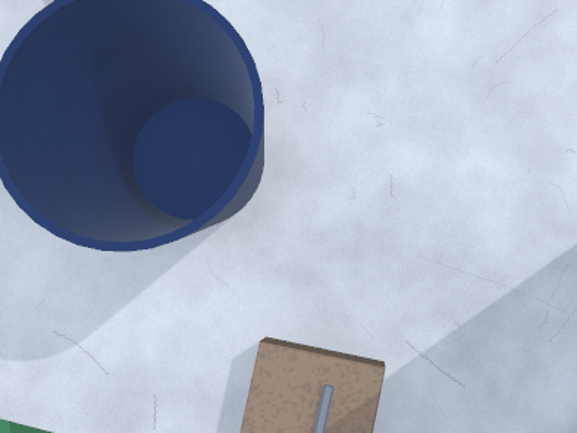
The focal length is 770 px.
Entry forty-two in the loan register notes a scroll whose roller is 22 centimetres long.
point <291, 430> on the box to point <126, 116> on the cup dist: 14.6 centimetres
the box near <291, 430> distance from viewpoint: 31.1 centimetres
